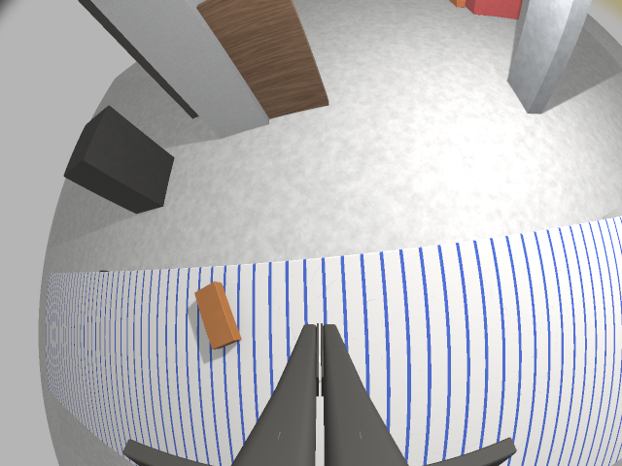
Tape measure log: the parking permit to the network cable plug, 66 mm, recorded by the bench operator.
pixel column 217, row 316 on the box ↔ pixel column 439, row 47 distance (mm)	2257
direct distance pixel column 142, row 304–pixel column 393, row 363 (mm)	493
